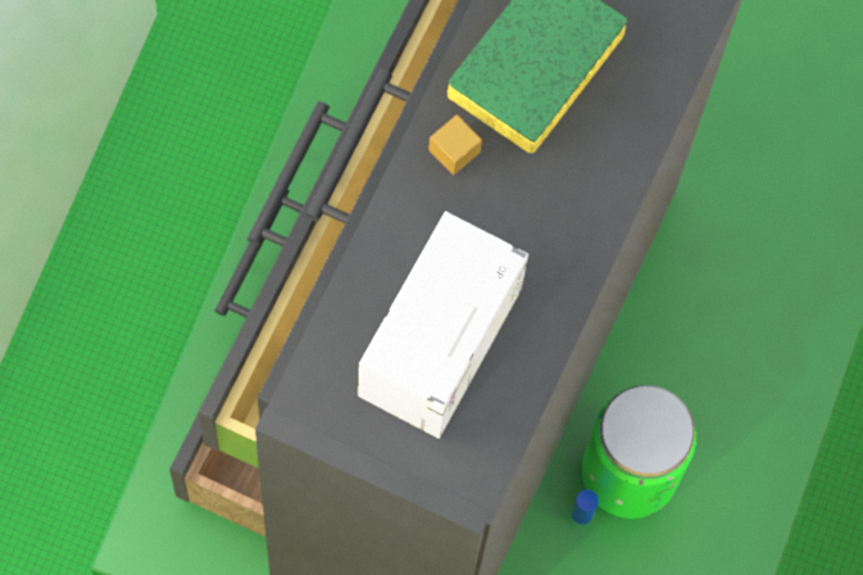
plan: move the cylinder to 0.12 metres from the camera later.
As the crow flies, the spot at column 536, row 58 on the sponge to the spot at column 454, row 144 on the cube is 0.09 metres.
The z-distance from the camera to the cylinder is 2.29 metres.
